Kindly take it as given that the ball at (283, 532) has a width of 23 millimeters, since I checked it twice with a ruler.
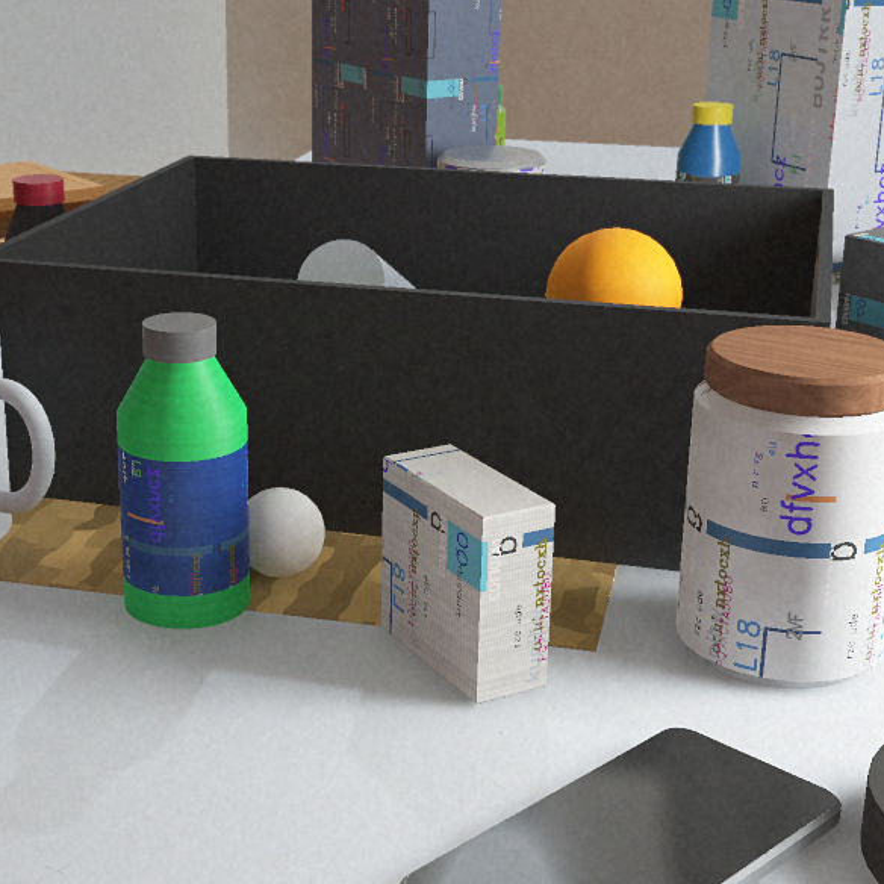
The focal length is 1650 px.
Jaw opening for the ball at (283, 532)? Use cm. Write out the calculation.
Actual size: about 2.3 cm (your figure)
So the width is 2.3 cm.
